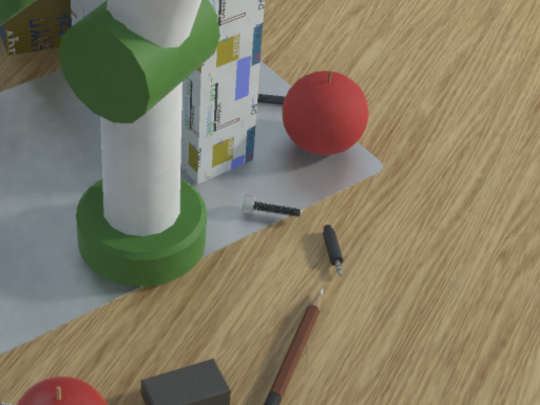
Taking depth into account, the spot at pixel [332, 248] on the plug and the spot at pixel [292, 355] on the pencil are 10.8 cm apart.
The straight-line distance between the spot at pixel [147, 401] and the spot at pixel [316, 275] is 17.2 cm.
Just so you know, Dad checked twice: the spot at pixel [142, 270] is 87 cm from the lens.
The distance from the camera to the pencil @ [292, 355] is 84.1 cm.
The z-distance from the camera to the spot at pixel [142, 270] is 87 cm.
